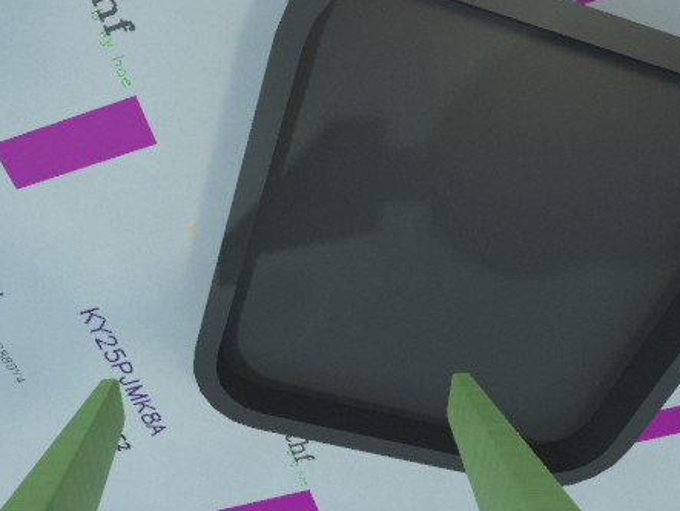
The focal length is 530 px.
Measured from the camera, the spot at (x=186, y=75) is 138 millimeters away.
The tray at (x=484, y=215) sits 161 millimeters from the camera.
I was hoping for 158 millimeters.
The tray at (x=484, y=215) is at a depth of 161 millimeters.
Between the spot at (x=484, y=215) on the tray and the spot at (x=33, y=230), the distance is 136 millimeters.
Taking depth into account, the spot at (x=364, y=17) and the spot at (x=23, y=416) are 178 millimeters apart.
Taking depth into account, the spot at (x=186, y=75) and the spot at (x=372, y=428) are 128 millimeters apart.
